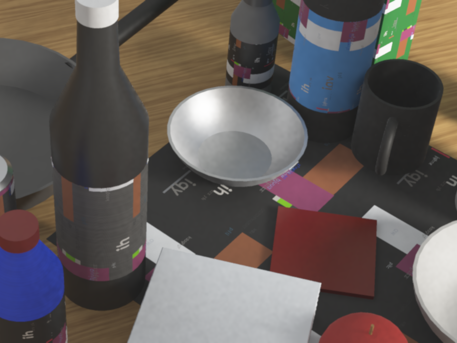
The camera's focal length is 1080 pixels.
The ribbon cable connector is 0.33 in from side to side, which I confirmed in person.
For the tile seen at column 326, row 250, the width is 4 in.
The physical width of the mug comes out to 3 in.
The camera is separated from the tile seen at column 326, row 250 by 38 in.
